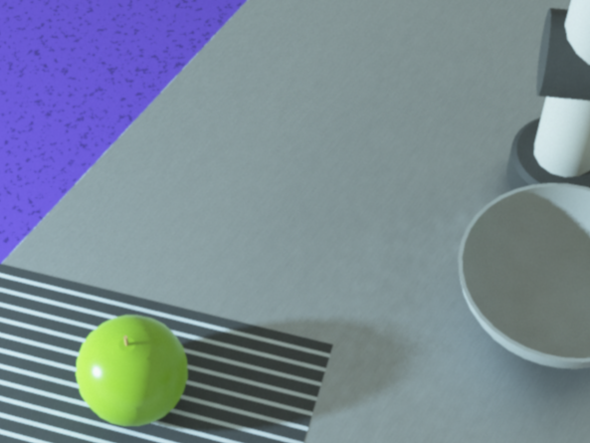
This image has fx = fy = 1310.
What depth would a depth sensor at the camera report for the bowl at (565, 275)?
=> 1040 mm
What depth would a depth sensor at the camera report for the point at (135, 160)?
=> 1109 mm
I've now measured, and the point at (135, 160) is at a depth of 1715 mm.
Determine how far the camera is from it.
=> 1715 mm
